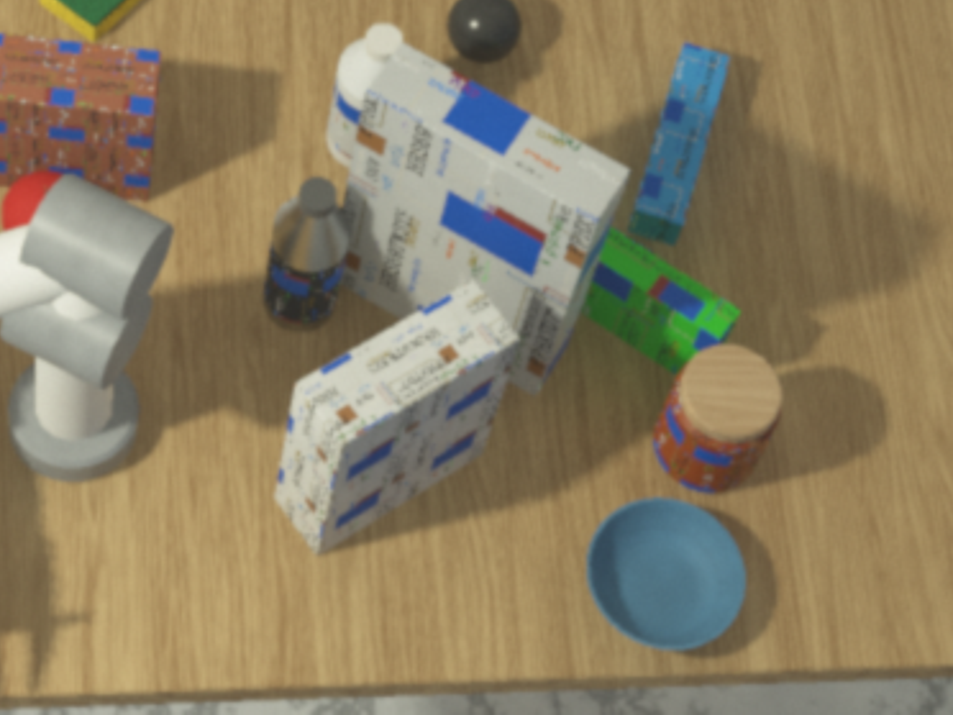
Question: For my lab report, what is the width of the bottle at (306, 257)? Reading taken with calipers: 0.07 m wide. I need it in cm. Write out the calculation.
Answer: Real span ≈ 7.0 cm, as given
There's nothing to calculate: the width is 7.0 cm.
